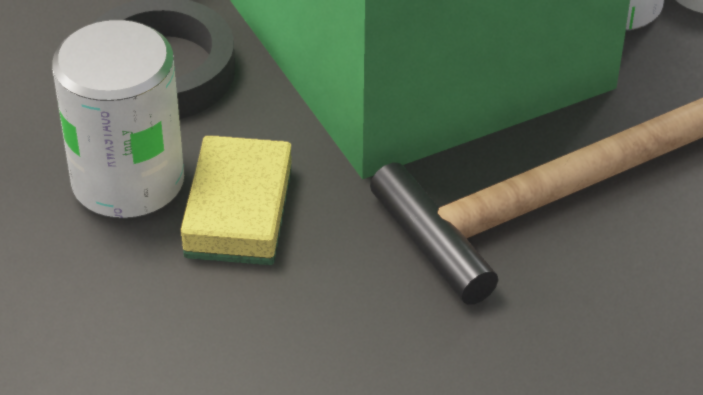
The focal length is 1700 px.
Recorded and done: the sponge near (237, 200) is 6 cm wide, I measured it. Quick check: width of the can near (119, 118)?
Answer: approx. 7.3 cm
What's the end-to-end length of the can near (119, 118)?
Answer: approx. 12.6 cm
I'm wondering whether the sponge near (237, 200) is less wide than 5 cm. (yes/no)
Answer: no
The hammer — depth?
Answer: approx. 109.6 cm
